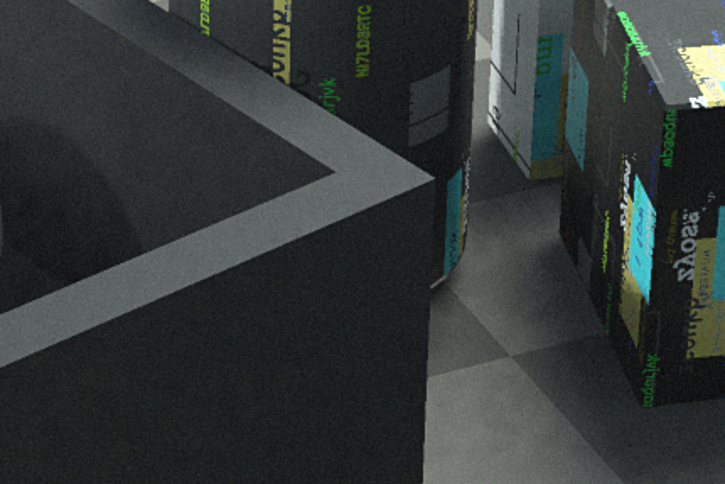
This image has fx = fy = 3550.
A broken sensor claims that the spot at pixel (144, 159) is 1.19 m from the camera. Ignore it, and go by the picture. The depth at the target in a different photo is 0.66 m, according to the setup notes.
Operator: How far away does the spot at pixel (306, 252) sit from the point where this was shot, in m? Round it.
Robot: 0.66 m
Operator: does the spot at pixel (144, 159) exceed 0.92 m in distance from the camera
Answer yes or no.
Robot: No
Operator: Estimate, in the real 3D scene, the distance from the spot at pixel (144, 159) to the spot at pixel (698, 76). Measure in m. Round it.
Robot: 0.11 m
